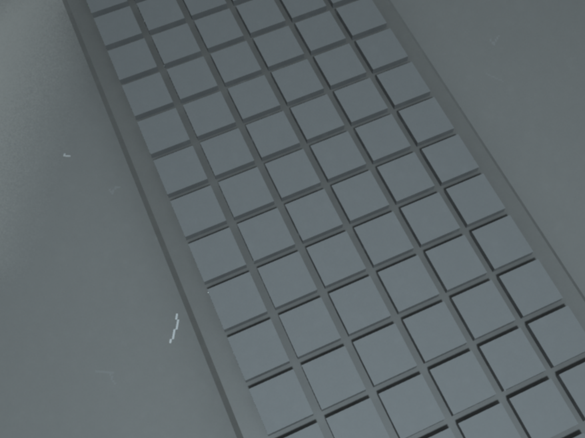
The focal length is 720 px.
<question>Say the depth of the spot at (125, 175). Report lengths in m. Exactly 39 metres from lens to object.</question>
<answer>I think there's been a mix-up: it looks like 0.291 metres, not 39 metres.</answer>
